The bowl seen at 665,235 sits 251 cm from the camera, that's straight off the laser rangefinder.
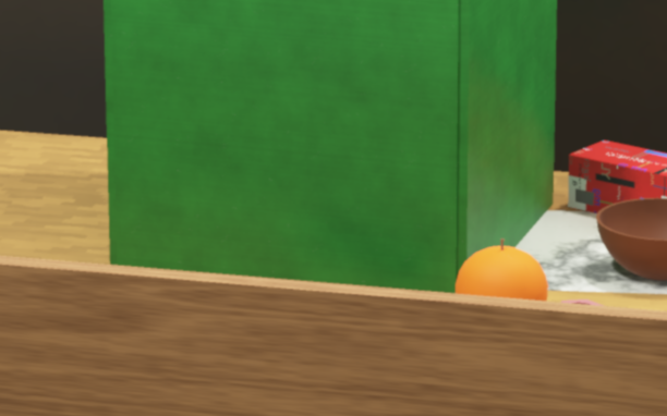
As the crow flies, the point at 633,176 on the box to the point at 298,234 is 32 cm.
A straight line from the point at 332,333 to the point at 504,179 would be 43 cm long.
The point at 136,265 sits 248 cm from the camera.
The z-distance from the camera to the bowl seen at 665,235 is 251 cm.
